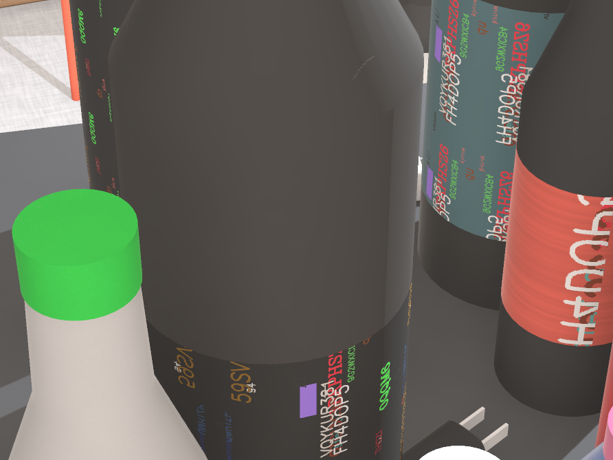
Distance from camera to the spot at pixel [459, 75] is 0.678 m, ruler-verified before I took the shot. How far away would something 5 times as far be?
3.39 m
